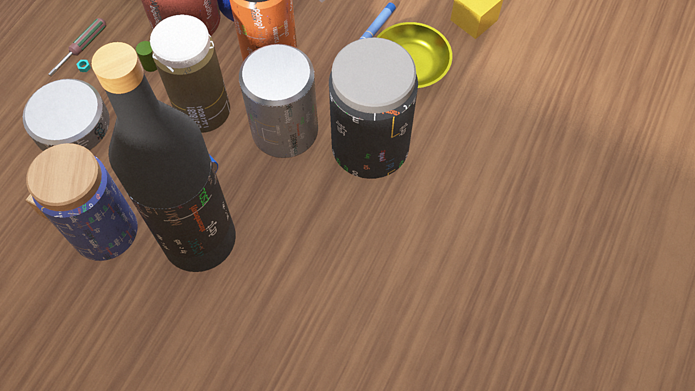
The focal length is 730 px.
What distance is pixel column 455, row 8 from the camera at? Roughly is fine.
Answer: ~0.85 m
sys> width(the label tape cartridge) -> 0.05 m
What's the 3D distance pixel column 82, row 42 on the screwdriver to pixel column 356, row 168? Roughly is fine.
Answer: ~0.36 m
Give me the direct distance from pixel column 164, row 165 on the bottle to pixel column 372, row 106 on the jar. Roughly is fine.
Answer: ~0.2 m
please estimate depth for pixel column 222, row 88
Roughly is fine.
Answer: ~0.77 m
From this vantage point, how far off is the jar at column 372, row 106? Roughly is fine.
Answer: ~0.66 m
